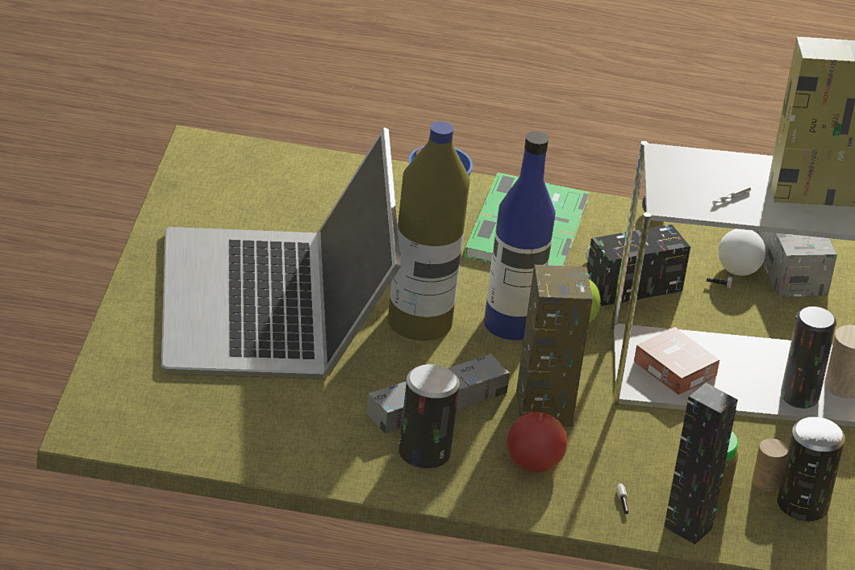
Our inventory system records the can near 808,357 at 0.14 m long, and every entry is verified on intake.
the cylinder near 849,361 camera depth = 3.58 m
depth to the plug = 3.4 m
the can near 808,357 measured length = 0.14 m
